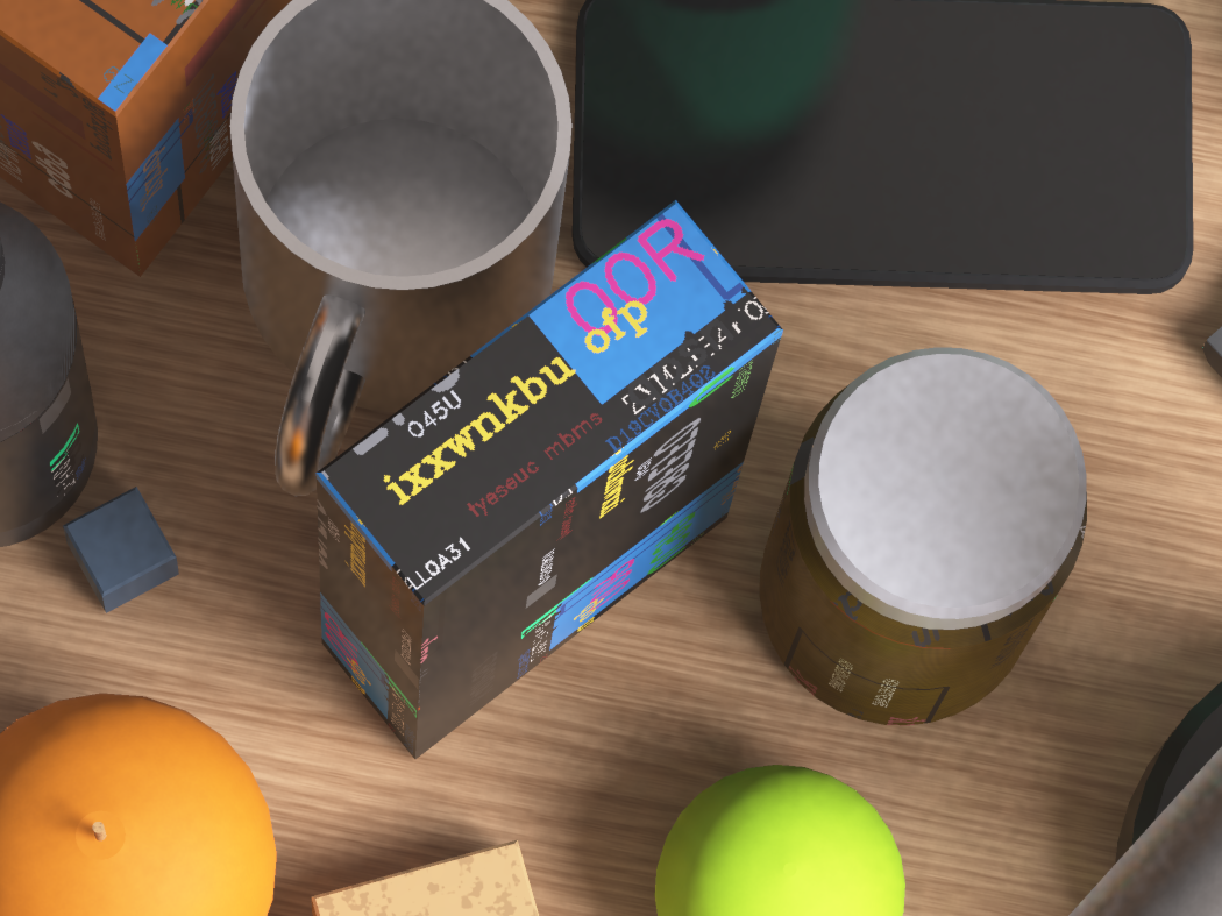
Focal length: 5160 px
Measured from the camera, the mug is 123 centimetres away.
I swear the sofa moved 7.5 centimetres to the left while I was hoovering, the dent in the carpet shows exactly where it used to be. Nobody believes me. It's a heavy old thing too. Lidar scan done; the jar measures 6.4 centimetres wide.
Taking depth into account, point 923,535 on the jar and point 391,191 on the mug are 19.2 centimetres apart.
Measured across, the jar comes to 6.4 centimetres.
